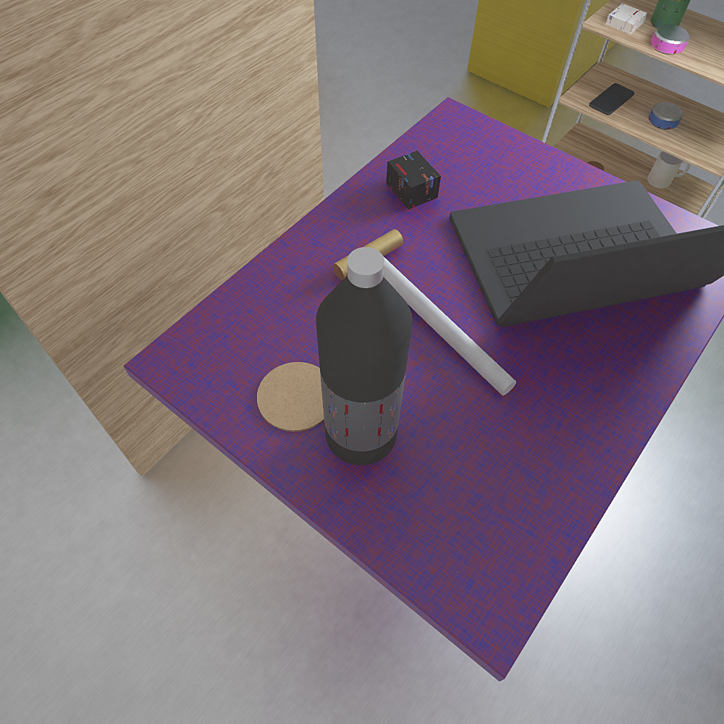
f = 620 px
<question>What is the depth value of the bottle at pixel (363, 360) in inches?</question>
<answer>21.3 inches.</answer>
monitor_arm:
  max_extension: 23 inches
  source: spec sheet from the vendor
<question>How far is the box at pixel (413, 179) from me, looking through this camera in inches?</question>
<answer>36.9 inches.</answer>
